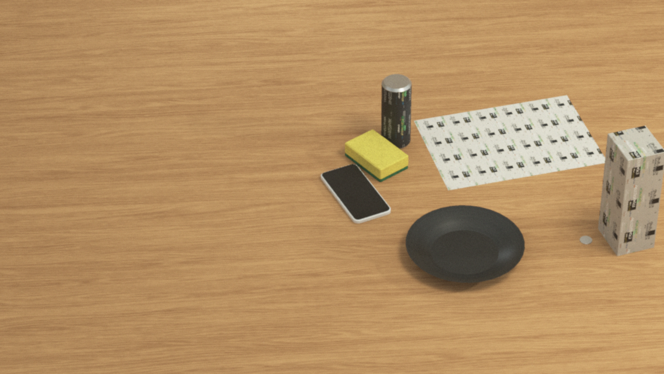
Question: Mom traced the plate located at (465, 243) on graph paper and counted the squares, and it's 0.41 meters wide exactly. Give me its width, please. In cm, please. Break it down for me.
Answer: Actual size ≈ 41.0 cm, as given
No estimate is needed, so the answer is 41.0 cm.
